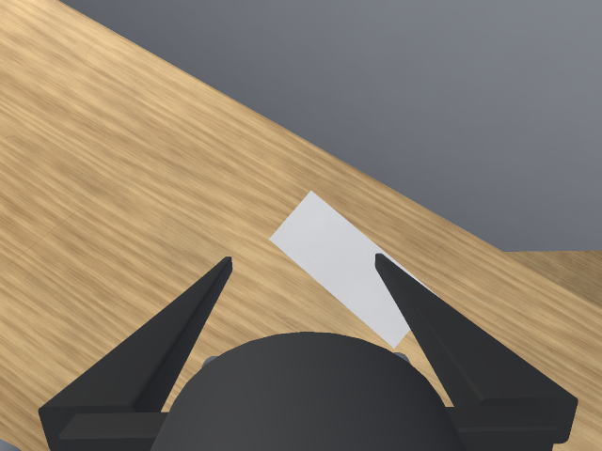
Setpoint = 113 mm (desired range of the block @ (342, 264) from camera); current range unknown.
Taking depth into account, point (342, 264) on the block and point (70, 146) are 212 mm apart.
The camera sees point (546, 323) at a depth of 192 mm.
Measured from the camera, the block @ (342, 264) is 184 mm away.
